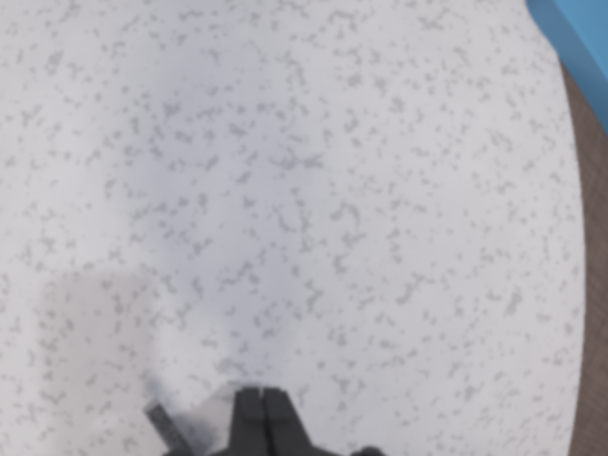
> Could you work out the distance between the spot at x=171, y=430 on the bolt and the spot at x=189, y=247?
The 3D distance between the spot at x=171, y=430 on the bolt and the spot at x=189, y=247 comes to 6.6 cm.
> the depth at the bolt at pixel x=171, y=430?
The camera is separated from the bolt at pixel x=171, y=430 by 13.6 cm.
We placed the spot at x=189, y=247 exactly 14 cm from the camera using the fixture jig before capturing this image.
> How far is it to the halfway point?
Going by the figure you gave, it's 7 cm.
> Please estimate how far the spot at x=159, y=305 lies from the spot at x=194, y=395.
Straight-line distance, the spot at x=159, y=305 to the spot at x=194, y=395: 3.4 cm.
